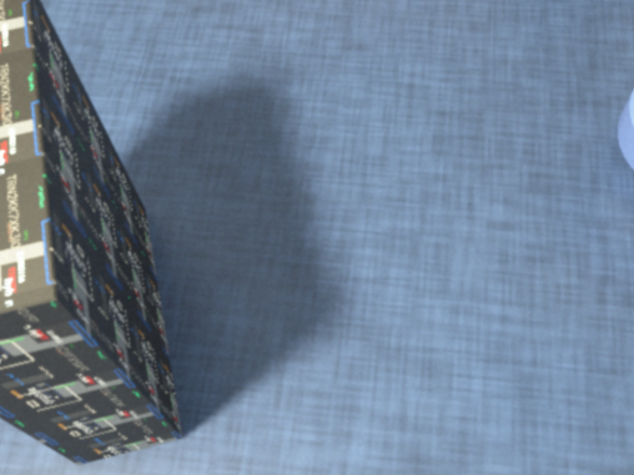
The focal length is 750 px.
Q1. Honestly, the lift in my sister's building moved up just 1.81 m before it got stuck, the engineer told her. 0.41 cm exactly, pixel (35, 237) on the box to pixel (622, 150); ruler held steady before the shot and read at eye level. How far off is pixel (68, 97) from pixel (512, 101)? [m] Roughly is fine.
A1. 0.33 m

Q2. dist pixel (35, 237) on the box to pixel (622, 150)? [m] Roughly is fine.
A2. That 0.41 cm doesn't fit this picture. I'd estimate 0.41 m.

